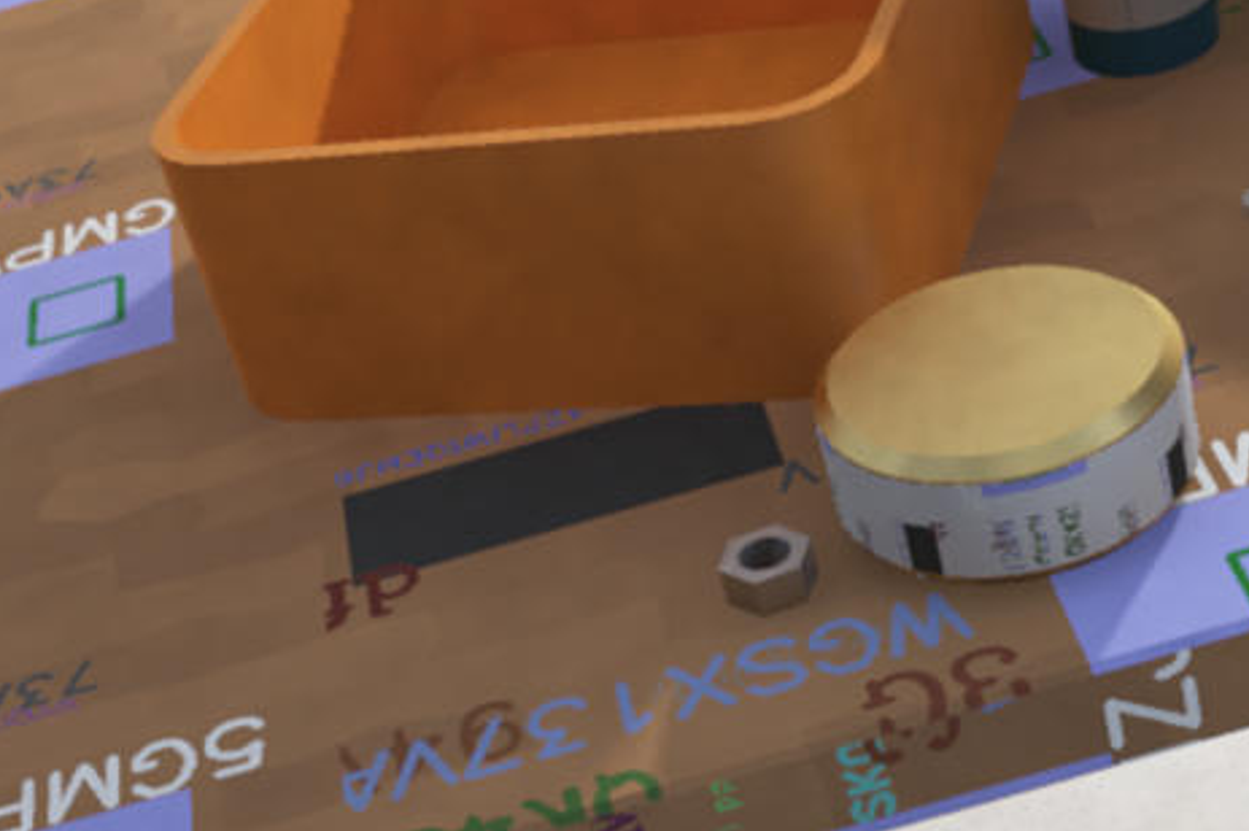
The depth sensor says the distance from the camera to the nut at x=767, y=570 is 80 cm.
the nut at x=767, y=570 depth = 80 cm
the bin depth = 86 cm
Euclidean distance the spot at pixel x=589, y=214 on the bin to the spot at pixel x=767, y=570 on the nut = 13 cm
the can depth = 78 cm
